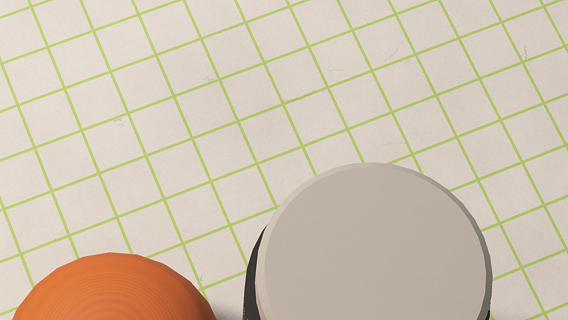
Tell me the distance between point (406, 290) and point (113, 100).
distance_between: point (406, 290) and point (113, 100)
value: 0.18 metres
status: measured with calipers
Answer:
0.18 metres
